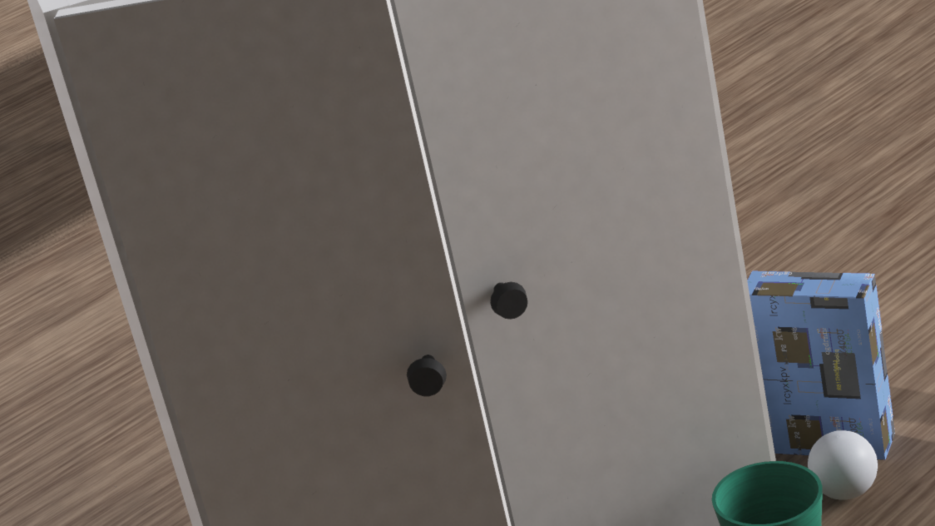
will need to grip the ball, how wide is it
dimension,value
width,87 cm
About 5 cm, going by the photo. Is 87 cm a typo?
